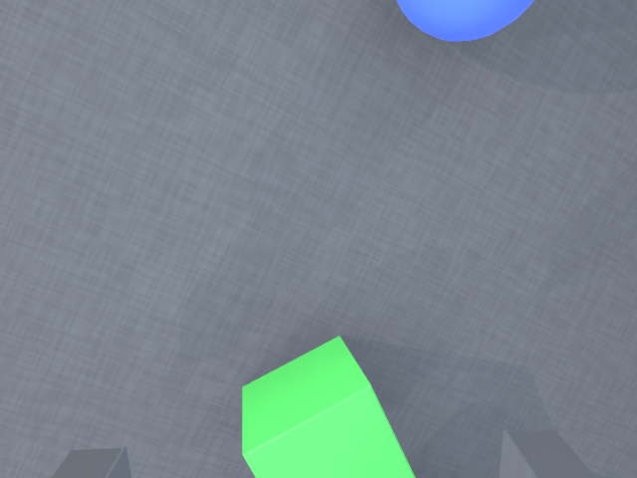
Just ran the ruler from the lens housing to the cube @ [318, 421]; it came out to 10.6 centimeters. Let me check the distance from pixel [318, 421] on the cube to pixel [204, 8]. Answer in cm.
Approximately 11.9 centimeters
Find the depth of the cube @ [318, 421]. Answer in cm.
10.6 centimeters
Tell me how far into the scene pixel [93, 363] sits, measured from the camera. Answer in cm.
Approximately 12.9 centimeters
